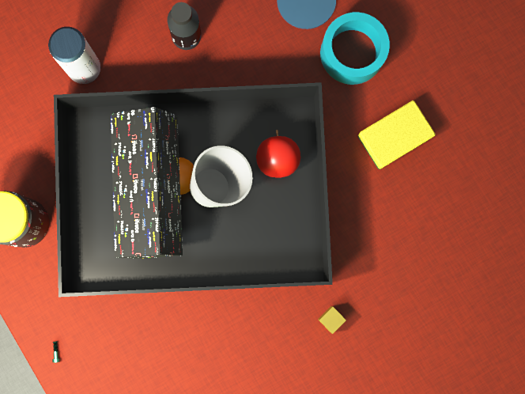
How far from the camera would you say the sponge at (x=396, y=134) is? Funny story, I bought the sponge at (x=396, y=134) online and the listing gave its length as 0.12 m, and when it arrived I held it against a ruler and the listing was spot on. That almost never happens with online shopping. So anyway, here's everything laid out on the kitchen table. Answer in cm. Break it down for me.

Physical size ≈ 12.0 cm (given)
Edge pixels: (368, 151), (424, 117)
Size in the image = sqrt((424 - 368)^2 + (151 - 117)^2) = 66 px
Focal length ≈ 810 px
Depth = focal length * physical size / size in the image = 810 * 12.0 / 66 = 147.3 cm
